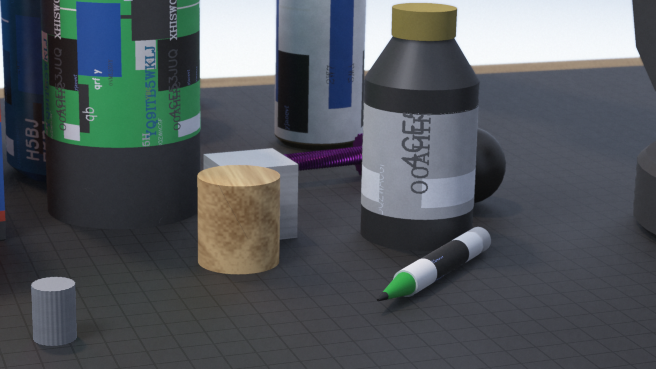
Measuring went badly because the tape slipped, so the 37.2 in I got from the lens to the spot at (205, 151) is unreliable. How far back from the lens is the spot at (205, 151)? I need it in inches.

32.3

